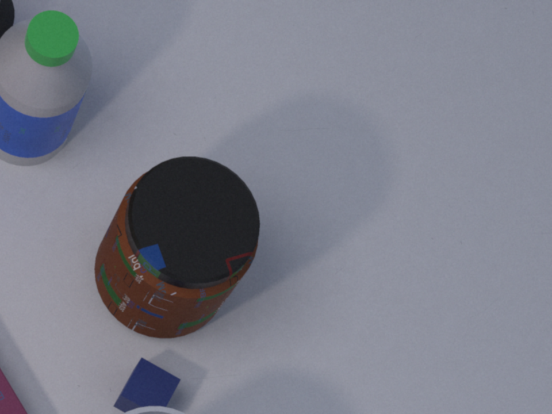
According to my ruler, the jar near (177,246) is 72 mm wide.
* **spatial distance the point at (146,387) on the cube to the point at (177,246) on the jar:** 91 mm.
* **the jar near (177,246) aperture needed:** 72 mm.
